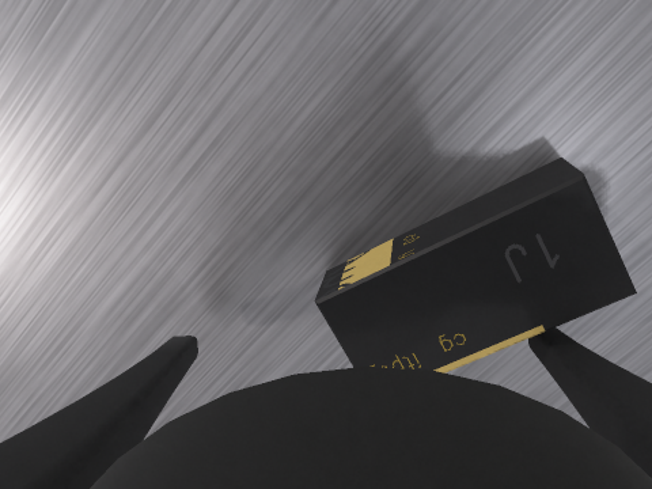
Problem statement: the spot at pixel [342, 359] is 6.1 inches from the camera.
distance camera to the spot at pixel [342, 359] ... 6.1 inches
